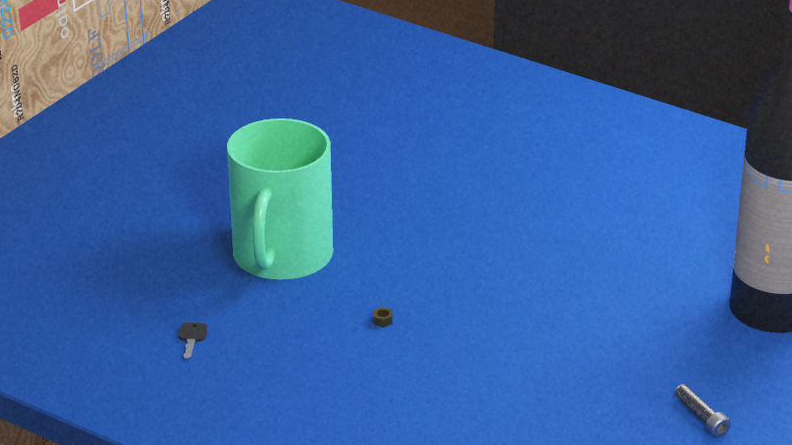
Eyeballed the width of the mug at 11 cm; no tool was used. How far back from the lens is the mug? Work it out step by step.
Real size ≈ 8.5 cm
Endpoints: (230, 200), (331, 197)
Size in pixels = √((331 - 230)² + (200 - 197)²) = 101 px
Focal length ≈ 2310 px
Distance from the camera = focal length · real size / size in pixels = 2310 · 8.5 / 101 = 194.4 cm
